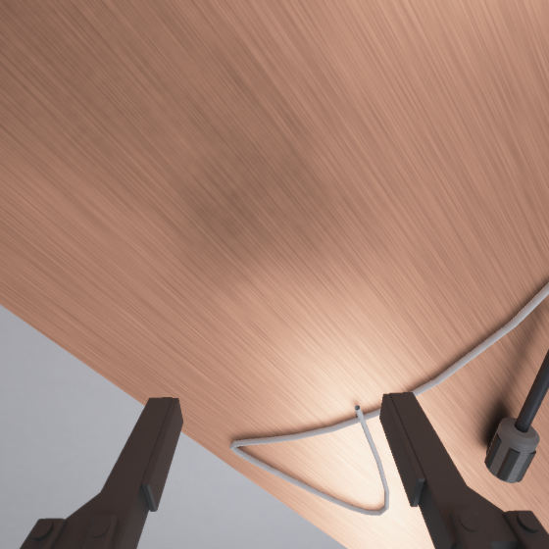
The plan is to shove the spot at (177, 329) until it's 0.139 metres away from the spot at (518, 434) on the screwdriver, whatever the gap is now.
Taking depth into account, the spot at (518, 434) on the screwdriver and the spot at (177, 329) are 0.22 metres apart.
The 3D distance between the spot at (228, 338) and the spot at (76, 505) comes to 2.369 metres.
